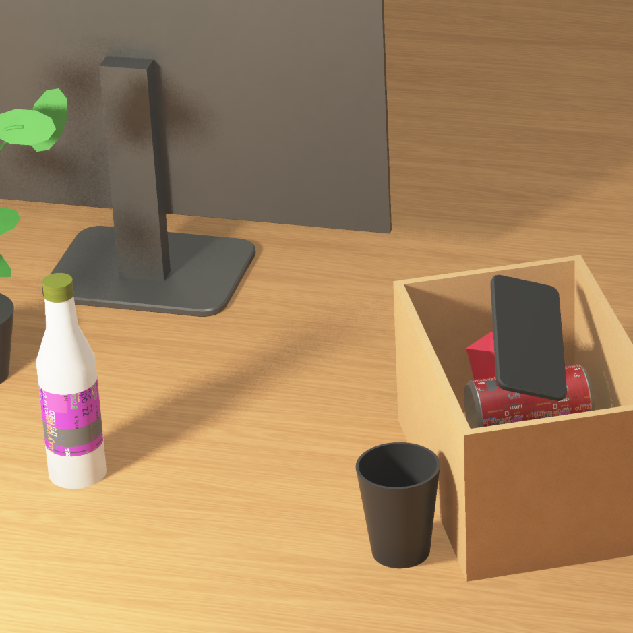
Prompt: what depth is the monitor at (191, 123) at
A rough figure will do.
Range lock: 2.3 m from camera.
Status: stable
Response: 2.3 m.

